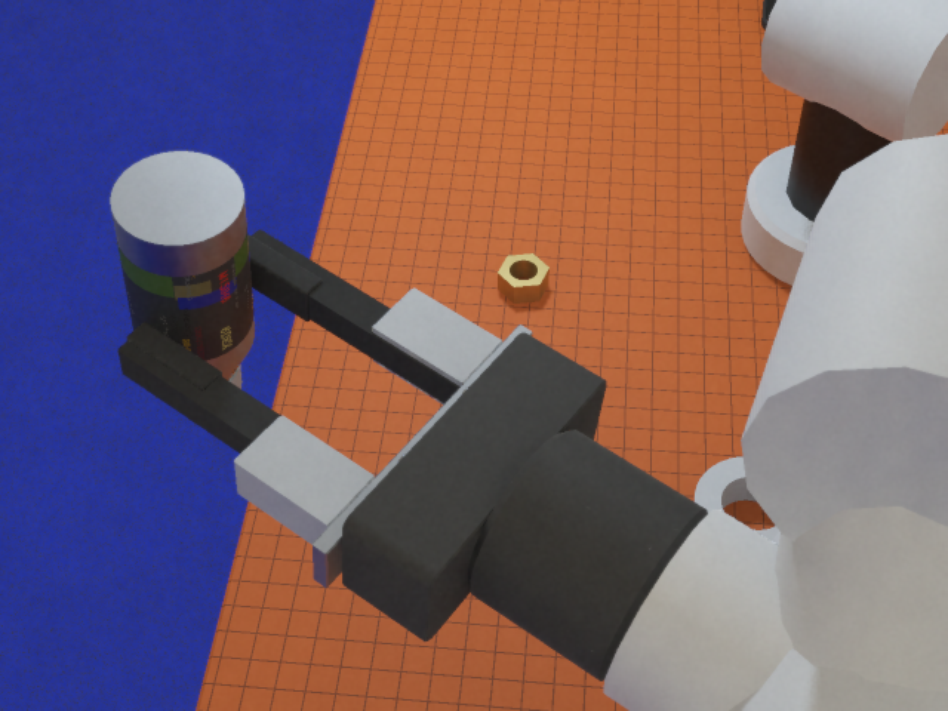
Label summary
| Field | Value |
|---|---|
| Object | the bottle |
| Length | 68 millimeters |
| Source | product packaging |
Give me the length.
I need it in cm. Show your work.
Actual span = 6.8 cm, as given
No estimate is needed, so the answer is 6.8 cm.
